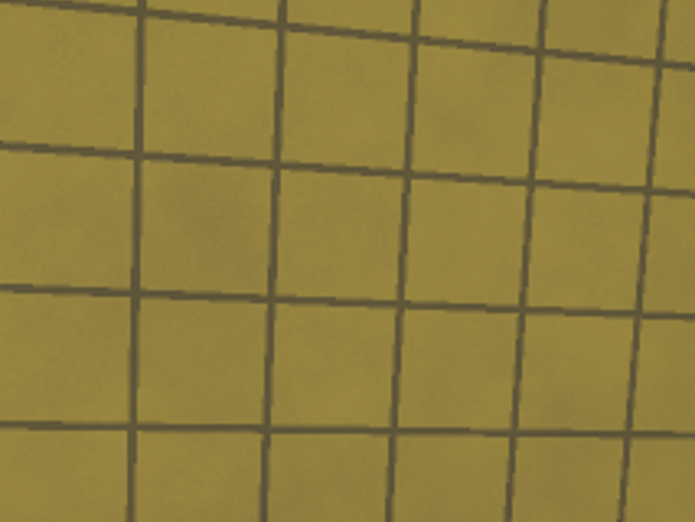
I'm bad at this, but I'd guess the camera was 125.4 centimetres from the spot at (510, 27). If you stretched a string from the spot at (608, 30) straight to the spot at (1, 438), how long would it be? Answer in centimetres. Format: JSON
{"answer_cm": 14.9}

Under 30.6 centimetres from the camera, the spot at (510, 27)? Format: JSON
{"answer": true}

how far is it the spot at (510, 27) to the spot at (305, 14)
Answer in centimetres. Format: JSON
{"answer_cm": 4.2}

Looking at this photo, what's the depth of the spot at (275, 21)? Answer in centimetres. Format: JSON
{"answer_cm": 21.9}

